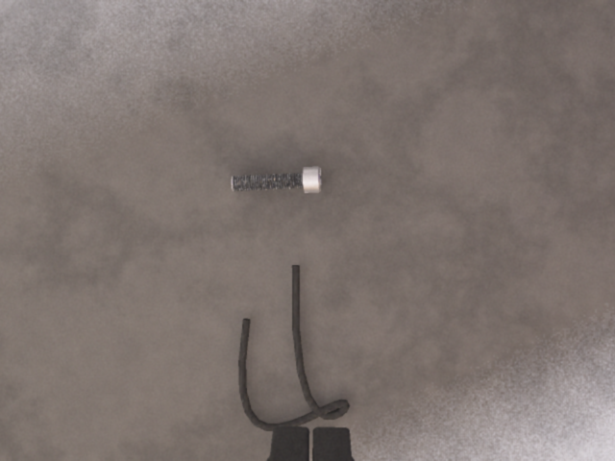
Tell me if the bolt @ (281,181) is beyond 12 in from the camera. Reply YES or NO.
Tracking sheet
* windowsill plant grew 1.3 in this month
YES
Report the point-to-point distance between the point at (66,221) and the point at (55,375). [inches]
3.9
